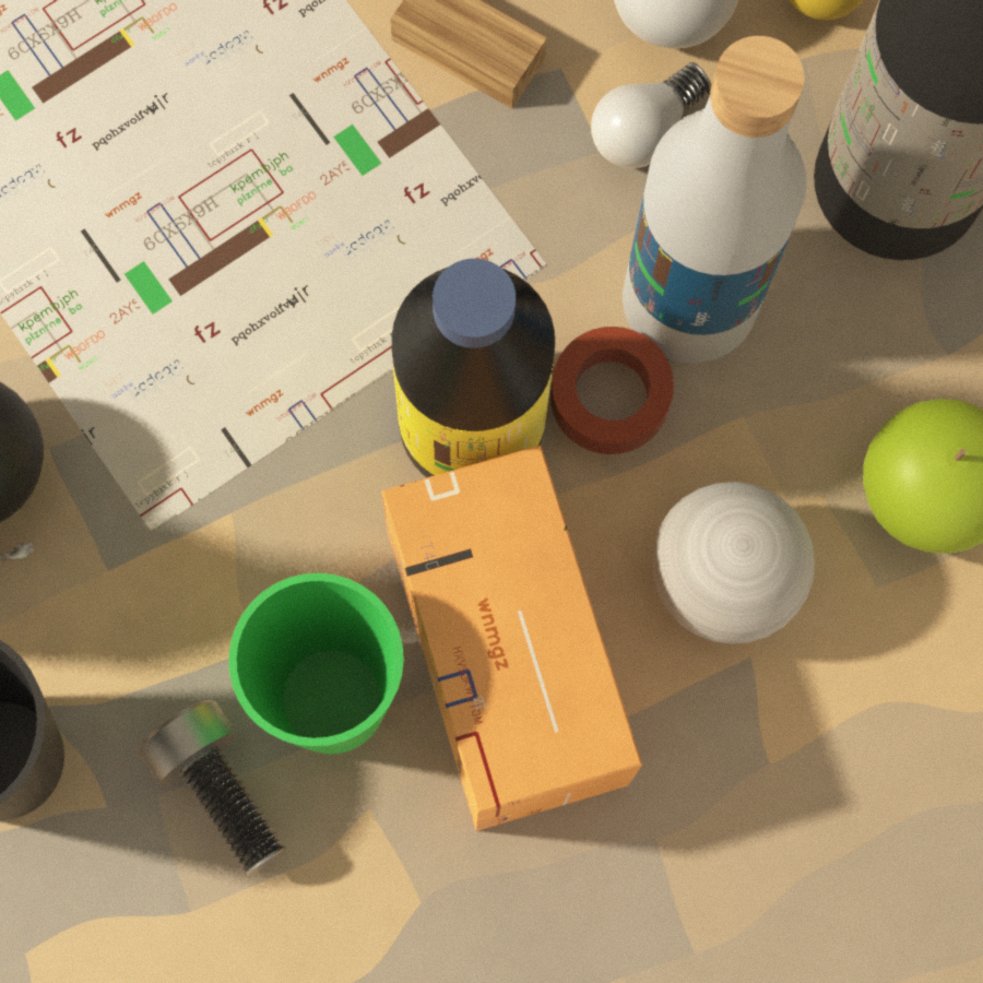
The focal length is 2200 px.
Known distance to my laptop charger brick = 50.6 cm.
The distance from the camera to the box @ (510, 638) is 85.8 cm.
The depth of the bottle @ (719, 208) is 80.7 cm.
